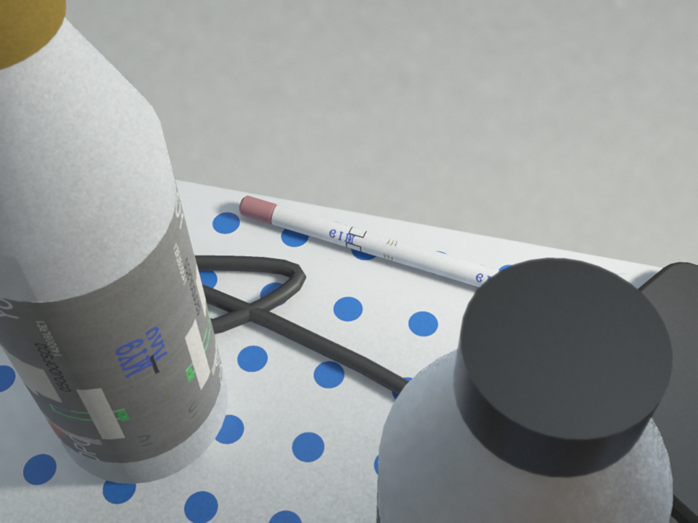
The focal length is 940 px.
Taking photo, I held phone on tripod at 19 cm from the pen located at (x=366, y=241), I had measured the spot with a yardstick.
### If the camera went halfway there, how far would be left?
9.5 cm.

